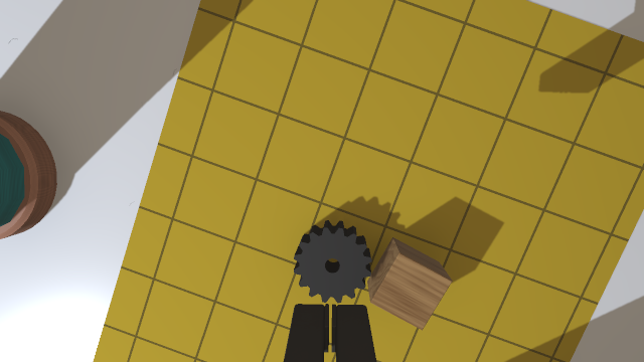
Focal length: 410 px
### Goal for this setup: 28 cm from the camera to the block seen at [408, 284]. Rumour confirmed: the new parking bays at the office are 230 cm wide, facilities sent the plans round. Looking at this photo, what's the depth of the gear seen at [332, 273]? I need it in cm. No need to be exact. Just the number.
26

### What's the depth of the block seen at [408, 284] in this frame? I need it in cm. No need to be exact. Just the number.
24

